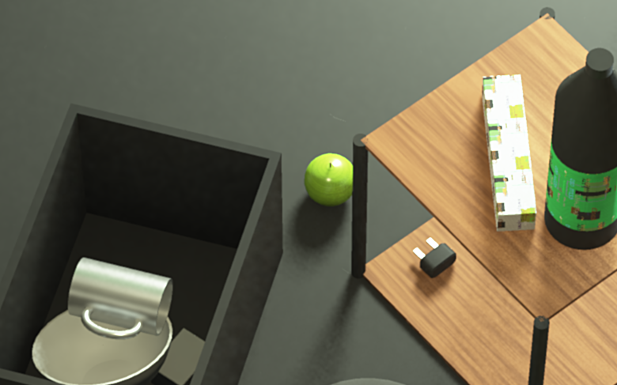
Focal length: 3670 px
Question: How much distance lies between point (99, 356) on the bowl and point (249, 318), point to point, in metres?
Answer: 0.19 meters

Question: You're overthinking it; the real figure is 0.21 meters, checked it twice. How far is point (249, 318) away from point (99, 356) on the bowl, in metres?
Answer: 0.21 meters

